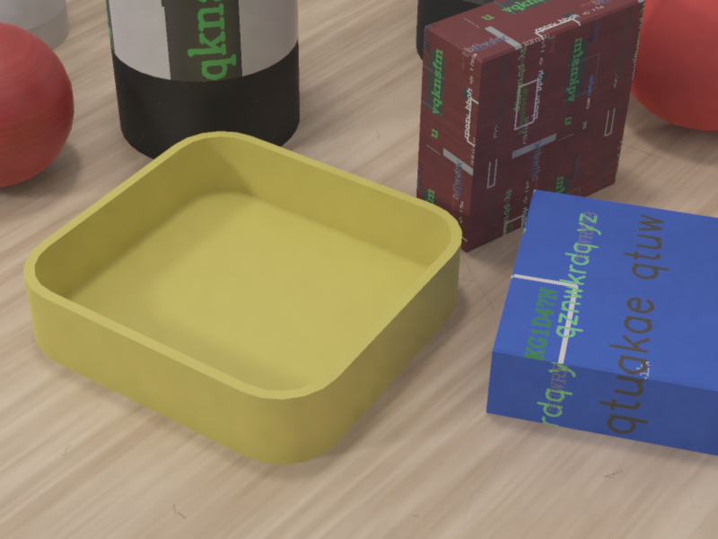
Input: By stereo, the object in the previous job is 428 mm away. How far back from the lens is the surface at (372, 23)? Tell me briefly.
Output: The z-distance from the camera to the surface at (372, 23) is 621 mm.
